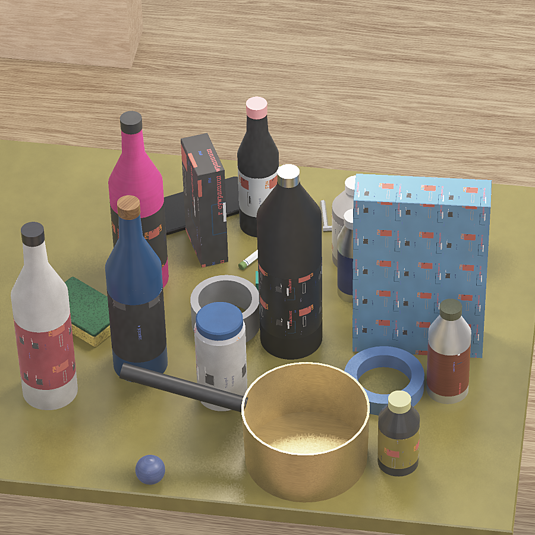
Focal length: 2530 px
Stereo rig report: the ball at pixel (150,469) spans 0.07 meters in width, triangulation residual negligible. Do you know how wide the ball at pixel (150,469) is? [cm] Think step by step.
True size = 7.0 cm, as given
There's nothing to calculate: the width is 7.0 cm.
